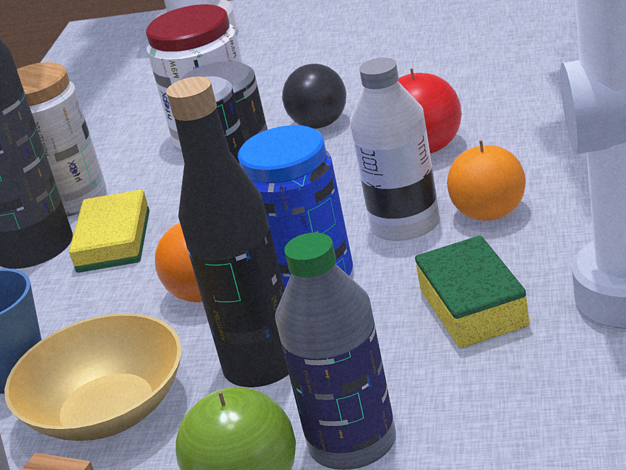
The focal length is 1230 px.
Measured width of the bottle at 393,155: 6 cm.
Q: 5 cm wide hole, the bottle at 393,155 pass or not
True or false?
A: False
